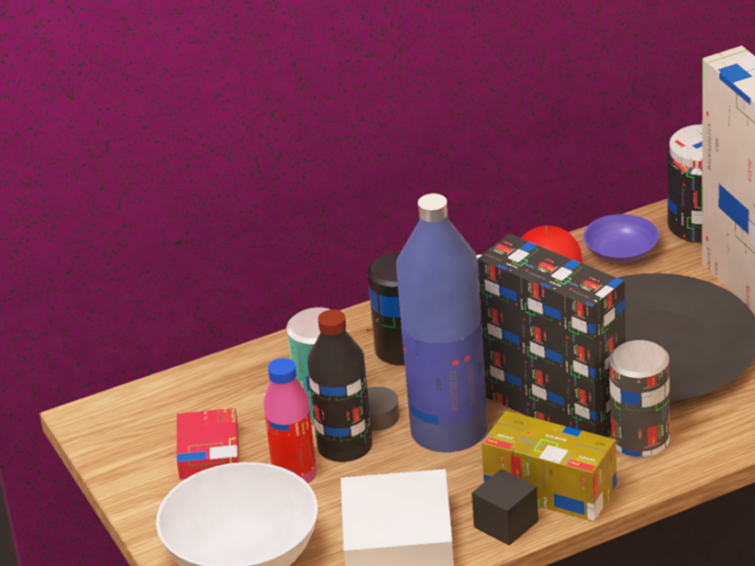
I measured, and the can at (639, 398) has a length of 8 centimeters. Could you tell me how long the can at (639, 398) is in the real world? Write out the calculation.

Real size = 8.0 cm (from the question)
No estimate is needed, so the answer is 8.0 cm.
